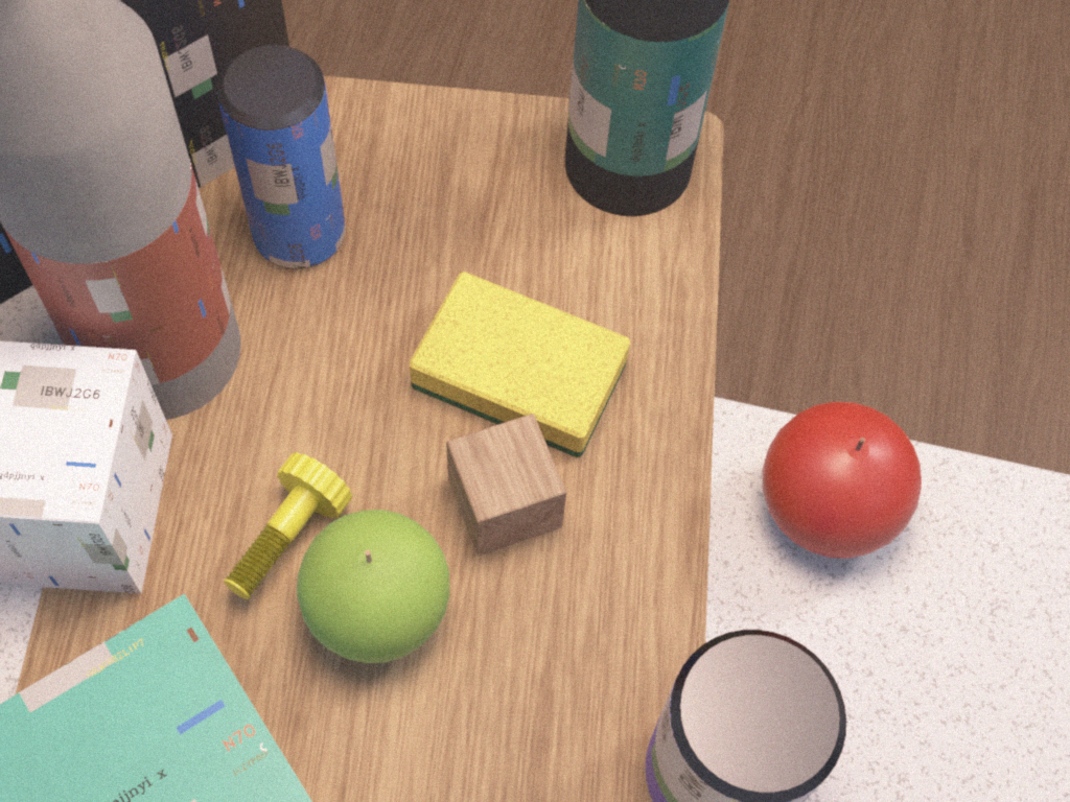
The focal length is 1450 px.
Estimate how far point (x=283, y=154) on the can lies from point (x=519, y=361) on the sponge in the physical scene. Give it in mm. about 162 mm
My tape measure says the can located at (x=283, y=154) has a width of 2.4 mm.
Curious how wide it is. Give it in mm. Roughly 51 mm. The 2.4 mm figure must have the wrong number or unit.
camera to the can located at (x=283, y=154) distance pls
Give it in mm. about 723 mm
